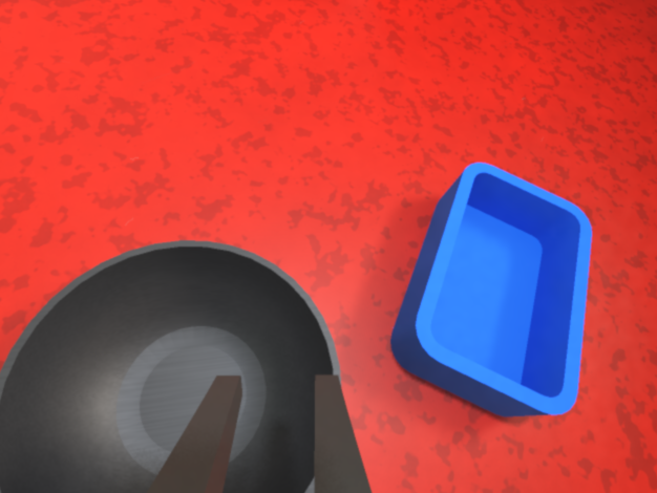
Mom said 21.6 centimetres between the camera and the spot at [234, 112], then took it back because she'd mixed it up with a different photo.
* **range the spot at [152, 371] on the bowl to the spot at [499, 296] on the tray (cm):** 19.8
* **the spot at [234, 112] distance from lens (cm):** 26
